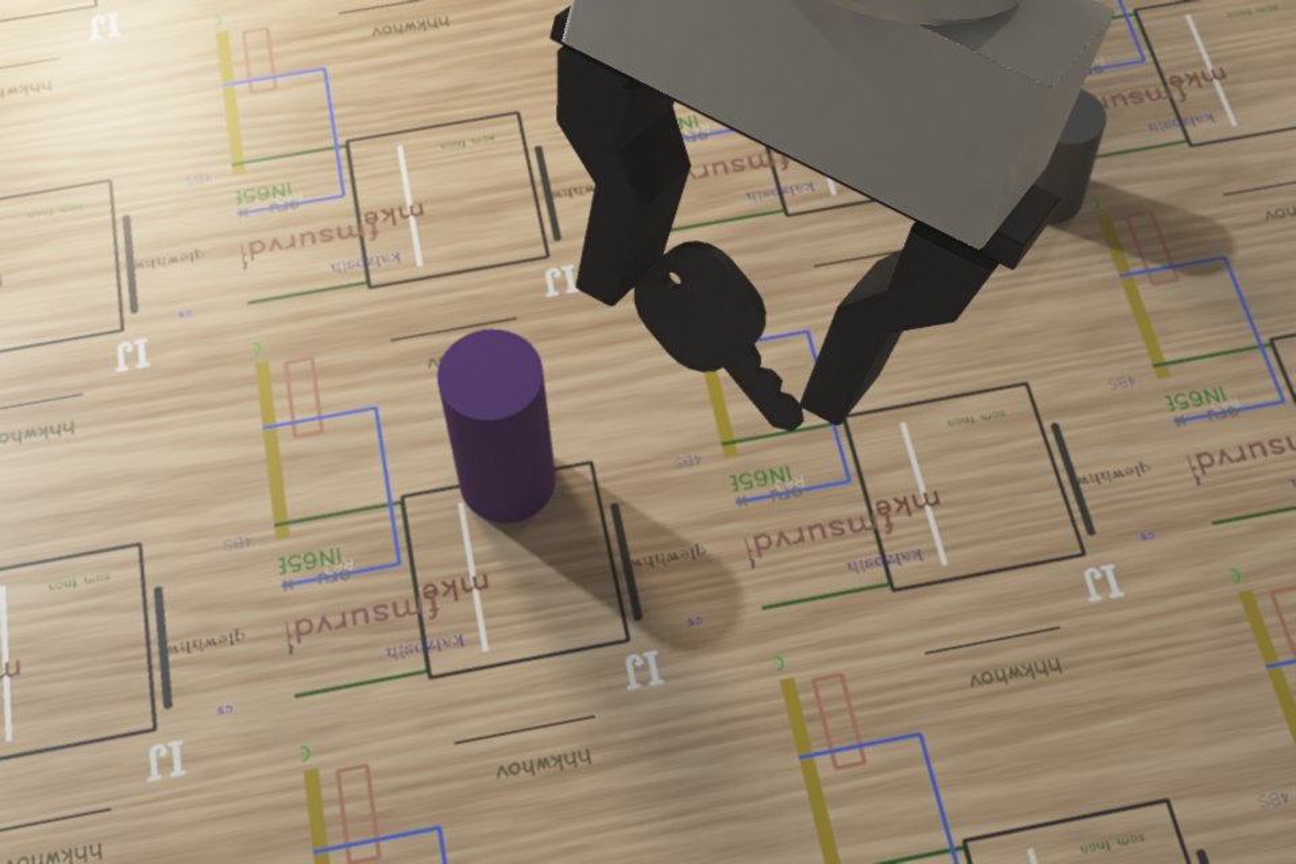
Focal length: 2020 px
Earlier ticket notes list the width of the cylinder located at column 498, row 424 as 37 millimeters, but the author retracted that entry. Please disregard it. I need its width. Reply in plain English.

Approximately 36 millimeters.

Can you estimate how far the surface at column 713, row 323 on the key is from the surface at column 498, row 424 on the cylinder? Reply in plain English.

About 291 millimeters.

